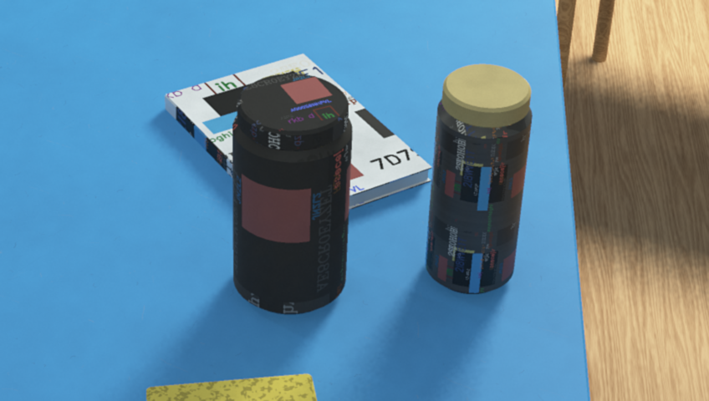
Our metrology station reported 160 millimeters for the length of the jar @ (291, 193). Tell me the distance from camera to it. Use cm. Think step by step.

Real size = 16.0 cm (as stated)
Opposite edges: (292, 73), (292, 313)
Size in the image = 313 − 73 = 240 px
Focal length ≈ 1690 px
Depth = focal length × real size / size in the image = 1690 × 16.0 / 240 = 112.7 cm
